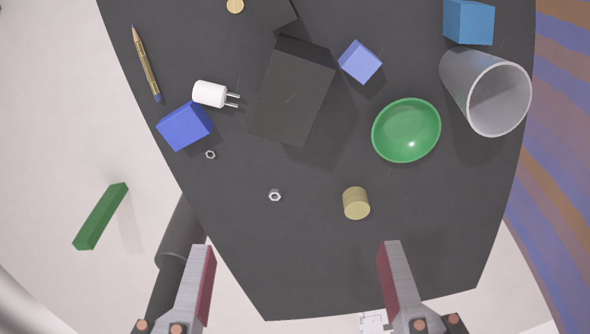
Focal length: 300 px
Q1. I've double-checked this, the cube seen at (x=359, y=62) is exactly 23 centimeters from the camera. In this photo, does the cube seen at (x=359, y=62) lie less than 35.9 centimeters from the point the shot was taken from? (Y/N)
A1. Y

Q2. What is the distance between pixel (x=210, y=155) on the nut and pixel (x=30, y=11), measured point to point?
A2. 121.9 centimeters

